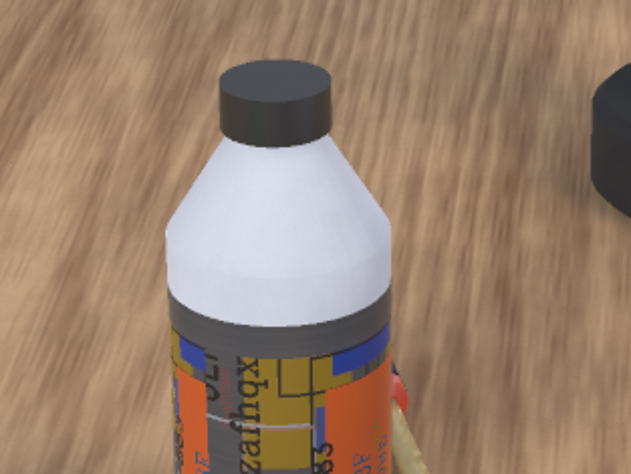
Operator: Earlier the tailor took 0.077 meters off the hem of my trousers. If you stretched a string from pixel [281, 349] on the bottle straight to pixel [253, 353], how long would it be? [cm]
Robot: 0.8
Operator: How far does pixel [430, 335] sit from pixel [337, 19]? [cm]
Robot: 28.7
